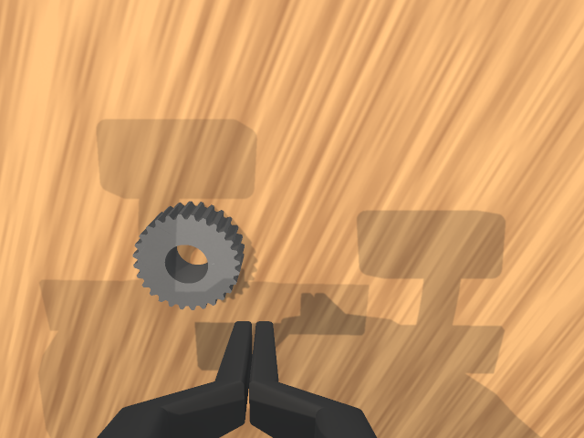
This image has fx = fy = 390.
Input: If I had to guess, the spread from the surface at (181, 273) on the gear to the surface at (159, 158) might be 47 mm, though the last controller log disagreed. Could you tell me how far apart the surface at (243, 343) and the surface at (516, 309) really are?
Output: 137 mm
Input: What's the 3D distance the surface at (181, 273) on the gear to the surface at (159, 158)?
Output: 46 mm
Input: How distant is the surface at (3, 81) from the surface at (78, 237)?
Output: 63 mm
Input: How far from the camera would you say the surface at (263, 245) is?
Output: 163 mm
